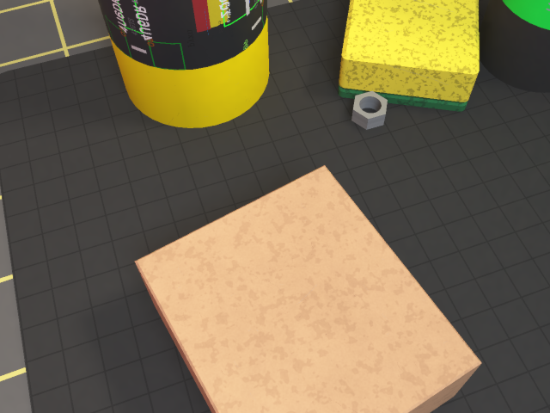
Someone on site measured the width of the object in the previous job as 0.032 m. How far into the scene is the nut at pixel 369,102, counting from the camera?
The camera is 0.31 m from the nut at pixel 369,102.

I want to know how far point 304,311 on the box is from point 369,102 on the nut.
Estimated: 0.138 m.

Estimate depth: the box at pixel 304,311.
Looks like 0.211 m.

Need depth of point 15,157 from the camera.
It's 0.299 m away.

